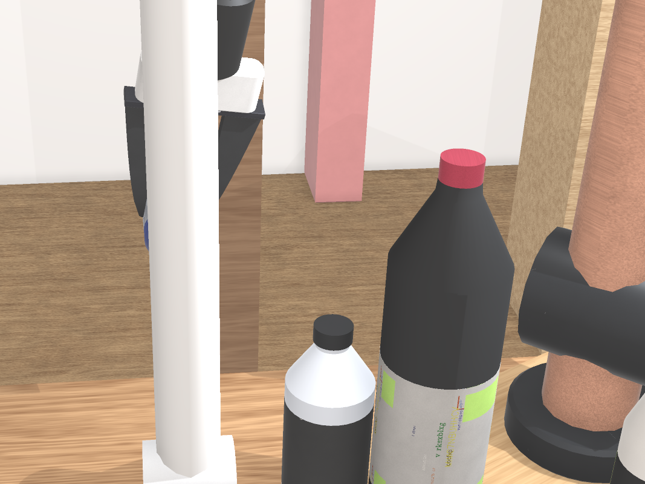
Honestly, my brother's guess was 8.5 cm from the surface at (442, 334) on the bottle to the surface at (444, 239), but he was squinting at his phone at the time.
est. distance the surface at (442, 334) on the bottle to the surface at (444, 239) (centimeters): 6.6
